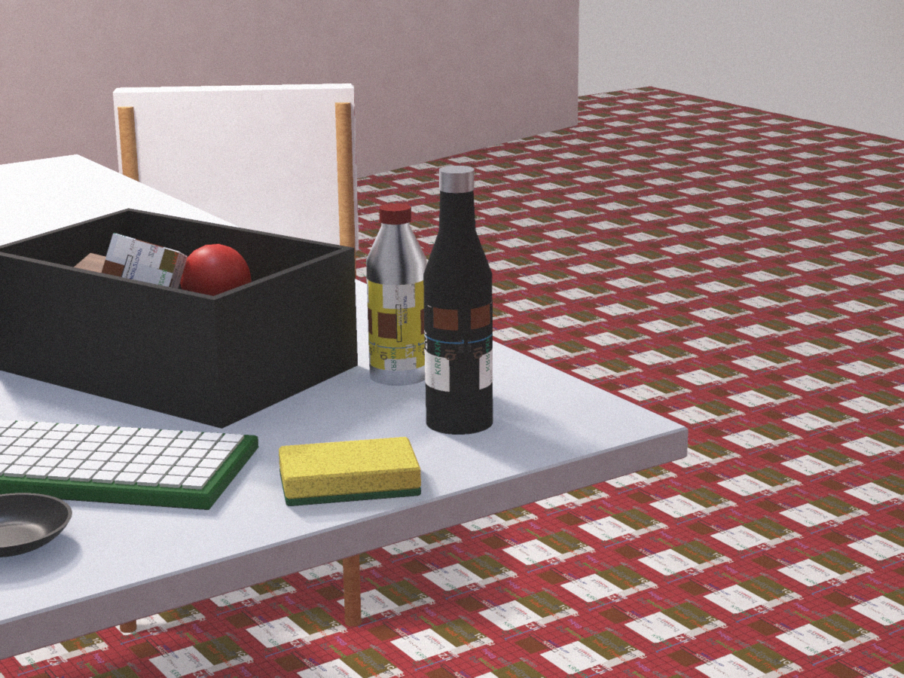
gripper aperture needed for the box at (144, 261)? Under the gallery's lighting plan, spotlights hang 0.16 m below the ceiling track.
The box at (144, 261): about 0.04 m.
